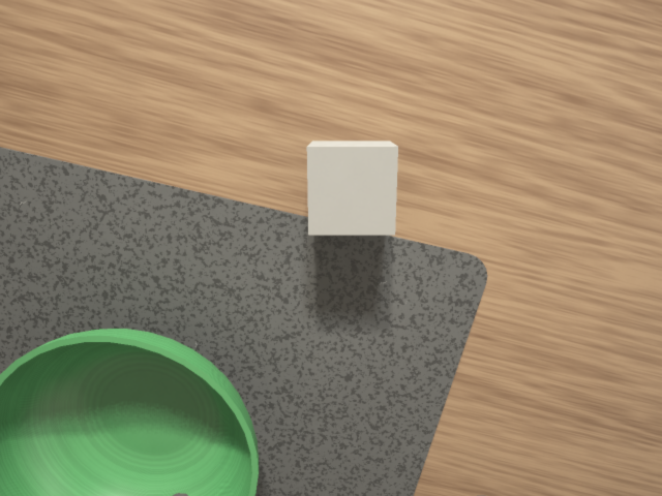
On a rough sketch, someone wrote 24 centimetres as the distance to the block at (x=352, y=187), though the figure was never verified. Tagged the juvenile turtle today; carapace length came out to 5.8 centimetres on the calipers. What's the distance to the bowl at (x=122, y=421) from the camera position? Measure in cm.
The depth is 26.5 centimeters.
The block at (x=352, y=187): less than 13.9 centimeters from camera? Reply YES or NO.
NO.
